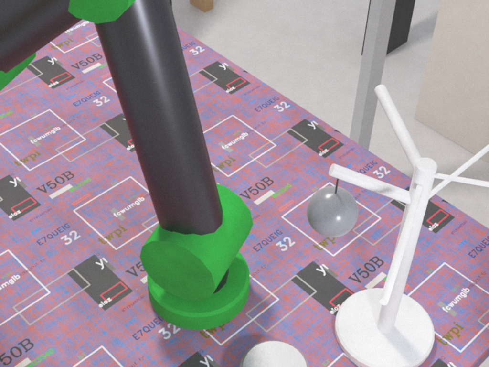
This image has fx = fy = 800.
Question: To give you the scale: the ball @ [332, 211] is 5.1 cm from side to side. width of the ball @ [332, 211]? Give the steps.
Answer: Actual span = 5.1 cm (given)
There's nothing to calculate: the width is 5.1 cm.
